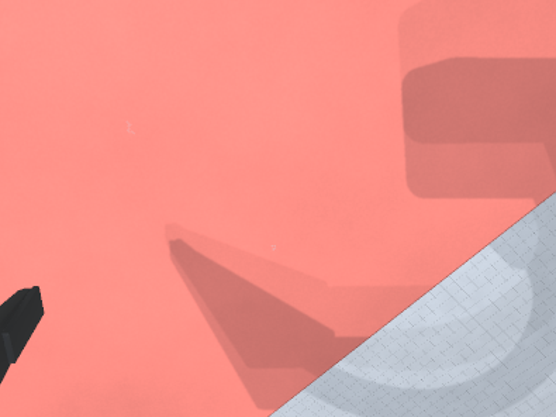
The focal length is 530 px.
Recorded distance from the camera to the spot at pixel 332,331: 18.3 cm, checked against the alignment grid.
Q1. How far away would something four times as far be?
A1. 73.2 cm

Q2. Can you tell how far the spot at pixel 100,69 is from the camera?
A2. 14.2 cm

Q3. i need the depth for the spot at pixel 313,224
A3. 16.6 cm

